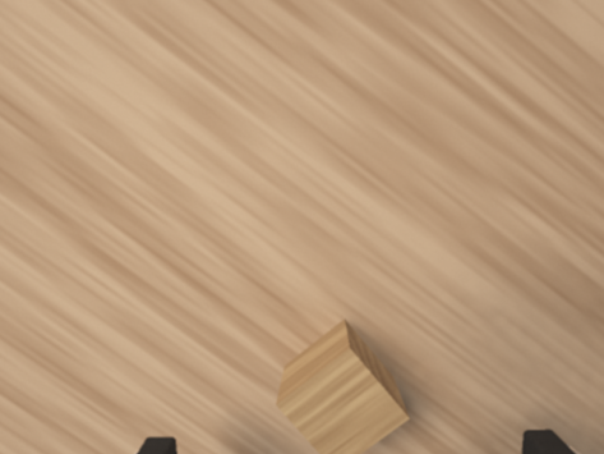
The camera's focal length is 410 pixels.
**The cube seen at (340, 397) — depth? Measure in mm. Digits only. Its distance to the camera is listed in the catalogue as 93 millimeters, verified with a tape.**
93

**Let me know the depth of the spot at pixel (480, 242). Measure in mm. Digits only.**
111

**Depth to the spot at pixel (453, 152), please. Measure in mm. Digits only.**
110

